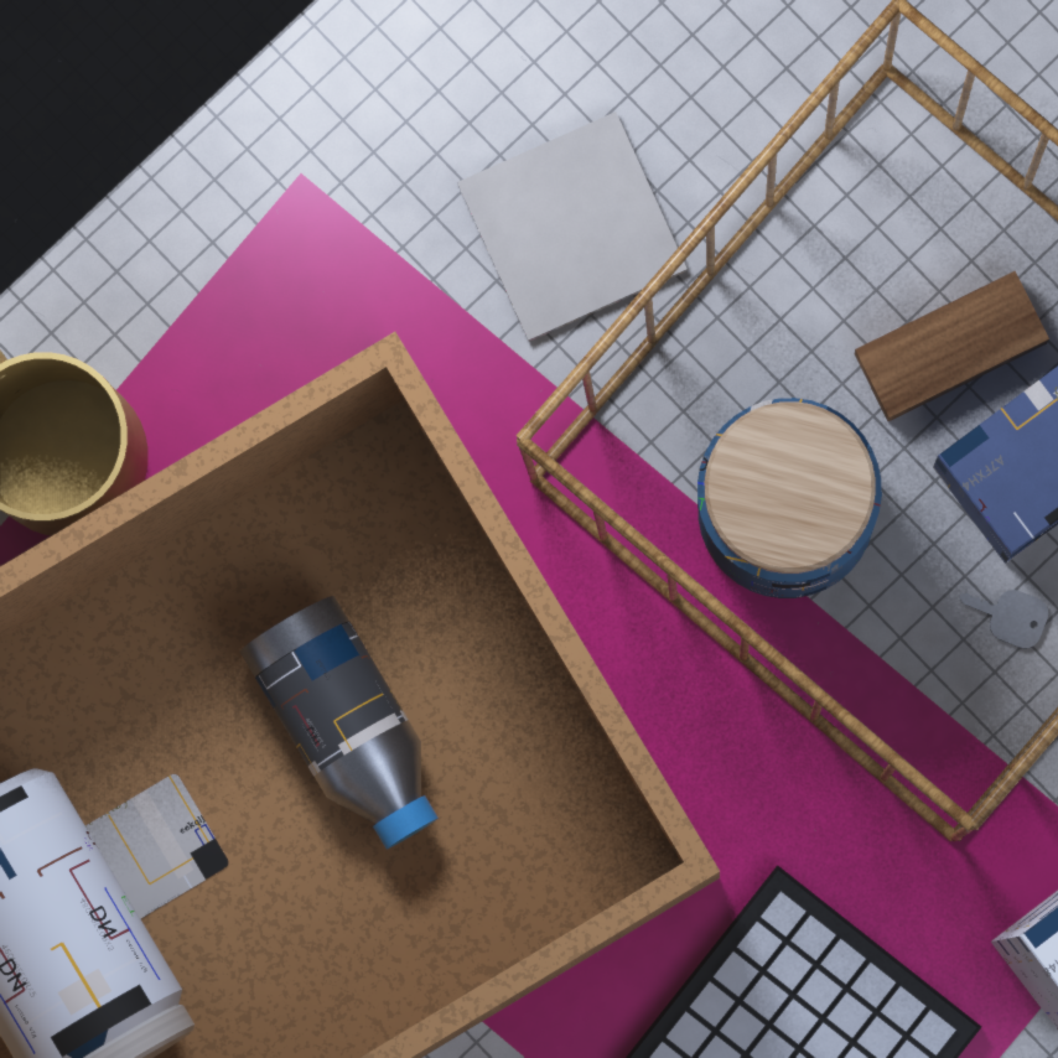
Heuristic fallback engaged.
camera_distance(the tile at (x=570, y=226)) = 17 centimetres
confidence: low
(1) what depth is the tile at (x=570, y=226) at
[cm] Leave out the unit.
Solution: 317
